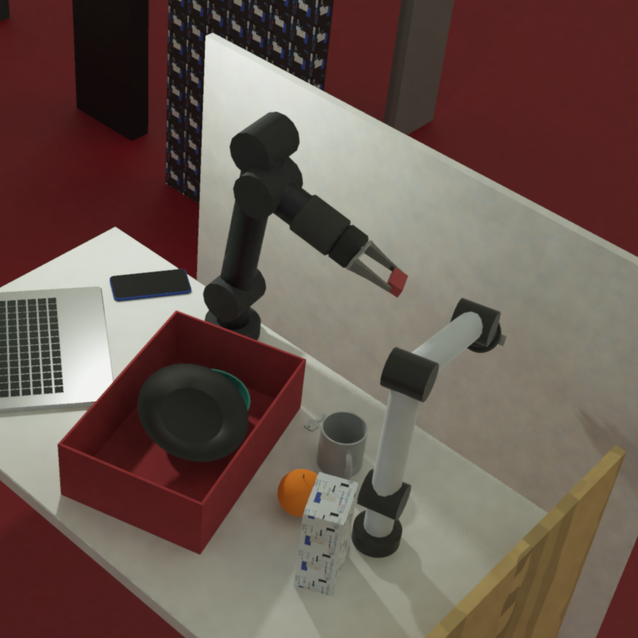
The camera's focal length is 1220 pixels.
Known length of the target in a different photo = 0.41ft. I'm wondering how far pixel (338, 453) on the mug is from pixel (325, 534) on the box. Estimated: 0.8ft.
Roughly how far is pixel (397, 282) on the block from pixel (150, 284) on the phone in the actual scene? Roughly 2ft in a straight line.
